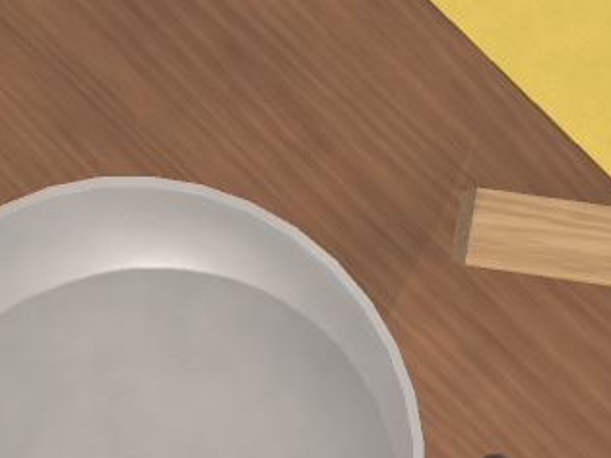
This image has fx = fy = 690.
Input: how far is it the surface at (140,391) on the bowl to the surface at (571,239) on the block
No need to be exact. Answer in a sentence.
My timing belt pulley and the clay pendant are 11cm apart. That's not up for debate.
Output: Measured point to point, the surface at (140,391) on the bowl and the surface at (571,239) on the block are 17cm apart.
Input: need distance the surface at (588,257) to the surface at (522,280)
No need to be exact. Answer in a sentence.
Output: Measured in 3D, the distance from the surface at (588,257) to the surface at (522,280) is 3cm.
